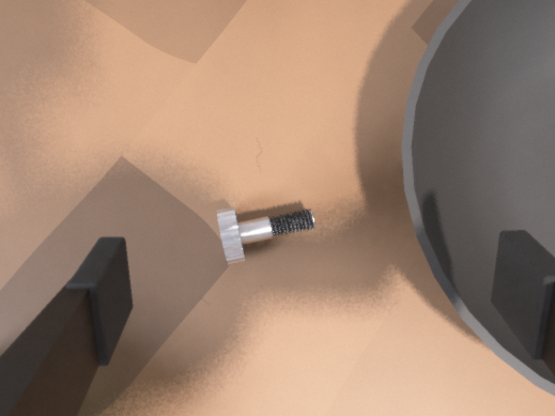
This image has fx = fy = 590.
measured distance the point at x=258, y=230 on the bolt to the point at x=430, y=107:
6.9 centimetres
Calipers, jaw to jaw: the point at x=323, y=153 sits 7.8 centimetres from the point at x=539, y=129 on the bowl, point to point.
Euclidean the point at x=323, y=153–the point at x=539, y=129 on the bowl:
7.8 centimetres
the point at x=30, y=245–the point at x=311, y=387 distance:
11.1 centimetres
